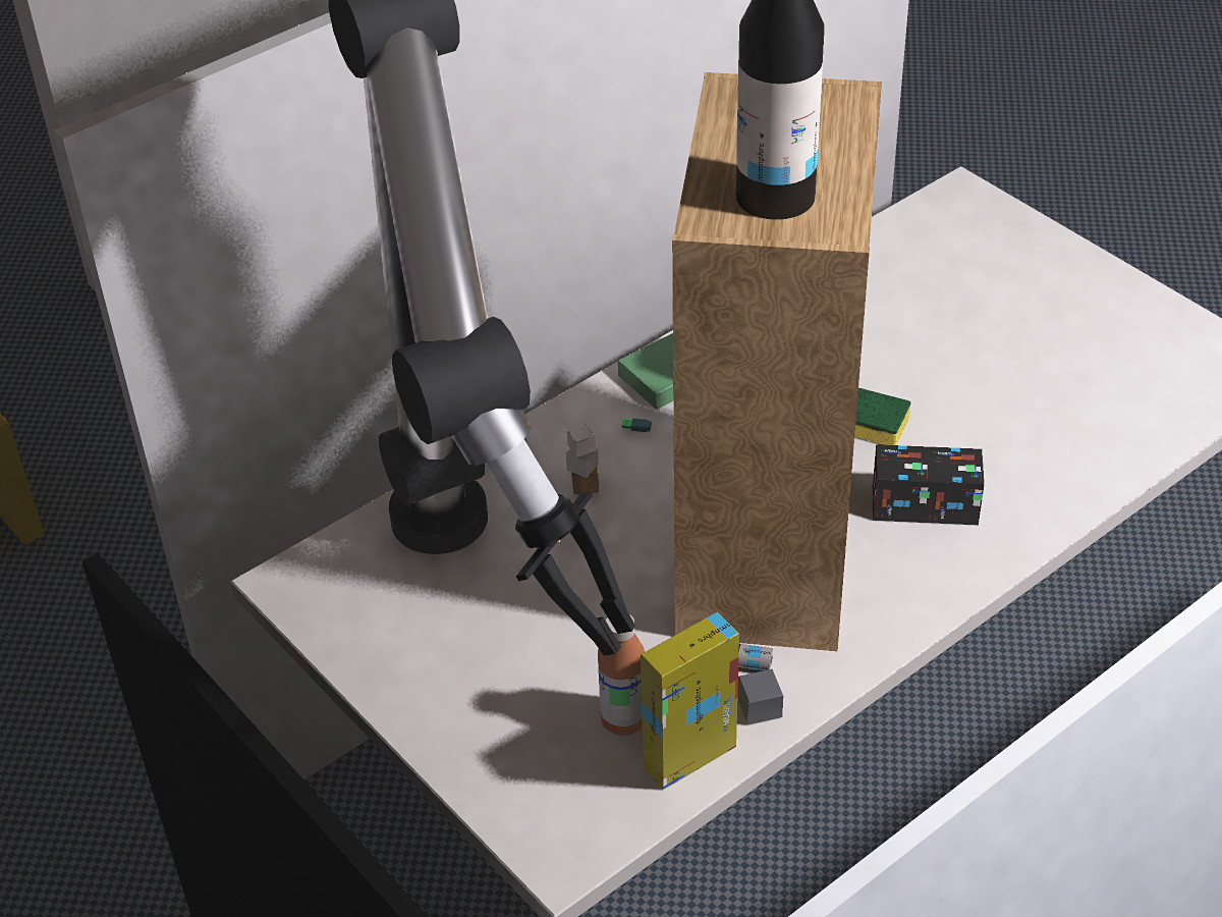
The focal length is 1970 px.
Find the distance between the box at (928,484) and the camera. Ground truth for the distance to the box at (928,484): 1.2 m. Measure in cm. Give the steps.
Distance = 120.0 cm (from the question)
There's nothing to calculate: the depth is 120.0 cm.
